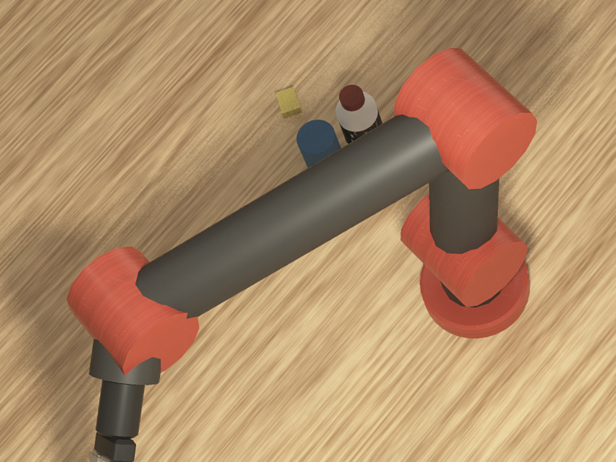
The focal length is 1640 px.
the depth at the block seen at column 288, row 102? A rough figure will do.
That's 212 cm.

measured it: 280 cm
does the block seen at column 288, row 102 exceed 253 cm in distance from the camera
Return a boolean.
True

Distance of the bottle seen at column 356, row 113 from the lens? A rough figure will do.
The depth is 264 cm.

